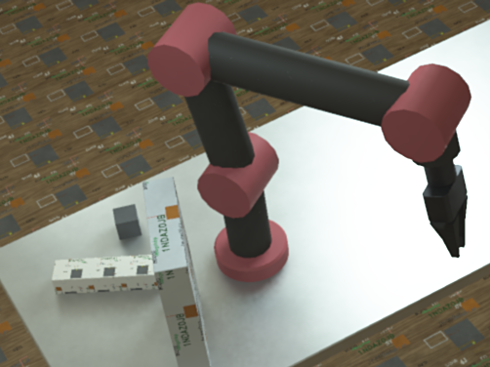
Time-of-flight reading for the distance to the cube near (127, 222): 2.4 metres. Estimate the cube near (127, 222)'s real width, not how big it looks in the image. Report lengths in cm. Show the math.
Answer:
Distance ≈ 240.0 cm, as given
Opposite edges: (115, 224), (138, 219)
Apparent size = √((138 - 115)² + (224 - 219)²) = 24 px
Focal length ≈ 1330 px
Real size = distance · apparent size / focal length = 240.0 · 24 / 1330 = 4.3 cm
